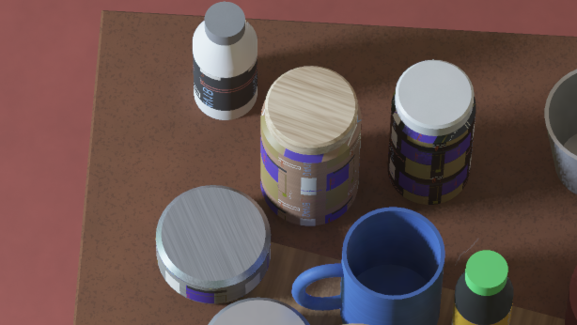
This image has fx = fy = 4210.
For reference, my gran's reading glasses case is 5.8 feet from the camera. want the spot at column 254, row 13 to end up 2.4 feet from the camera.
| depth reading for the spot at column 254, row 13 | 13.3 feet. |
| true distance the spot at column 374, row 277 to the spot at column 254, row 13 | 3.2 feet. |
